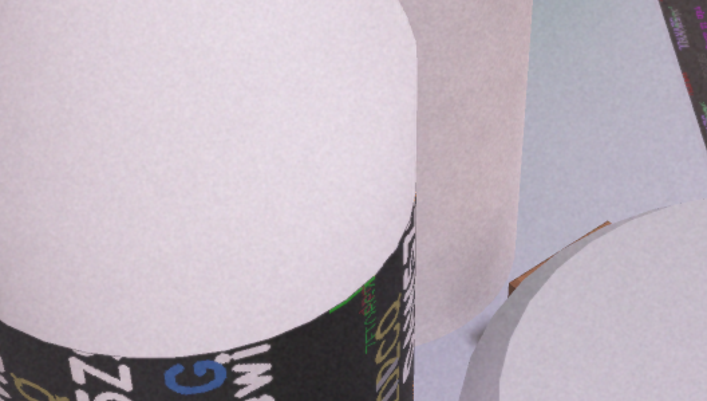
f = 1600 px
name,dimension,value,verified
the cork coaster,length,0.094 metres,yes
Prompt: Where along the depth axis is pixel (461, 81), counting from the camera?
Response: about 0.272 metres

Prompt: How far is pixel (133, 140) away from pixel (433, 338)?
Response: about 0.167 metres

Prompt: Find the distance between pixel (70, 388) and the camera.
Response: about 0.17 metres

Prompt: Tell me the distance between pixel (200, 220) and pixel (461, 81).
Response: about 0.125 metres

